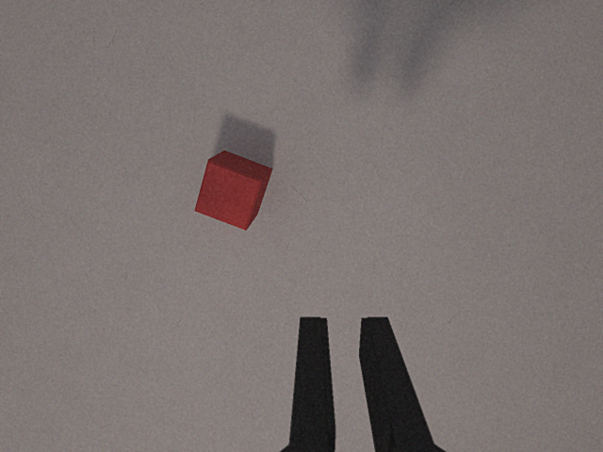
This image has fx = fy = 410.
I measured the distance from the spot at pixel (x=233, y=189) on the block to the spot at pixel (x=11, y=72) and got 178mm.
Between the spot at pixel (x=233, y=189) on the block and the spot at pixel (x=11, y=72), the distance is 178mm.
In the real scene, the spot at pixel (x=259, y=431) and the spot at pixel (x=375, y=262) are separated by 194mm, point to point.
